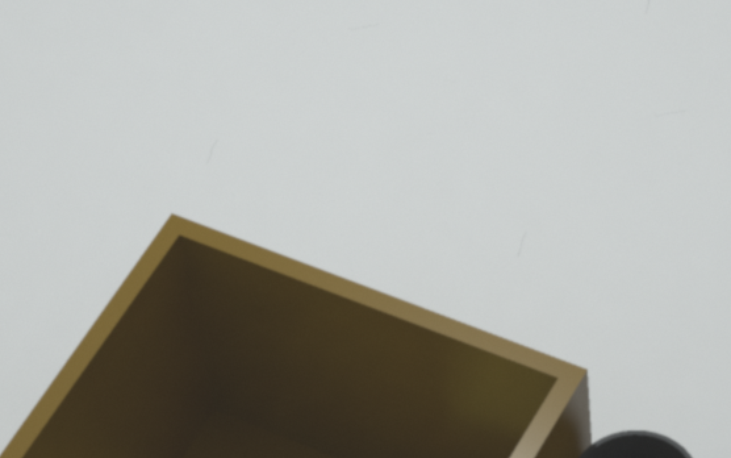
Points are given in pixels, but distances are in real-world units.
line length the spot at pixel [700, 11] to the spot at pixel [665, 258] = 0.2 m
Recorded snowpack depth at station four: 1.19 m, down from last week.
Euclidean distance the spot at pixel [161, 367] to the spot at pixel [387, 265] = 0.21 m
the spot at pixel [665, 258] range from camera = 2.12 m
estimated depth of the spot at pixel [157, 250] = 1.94 m
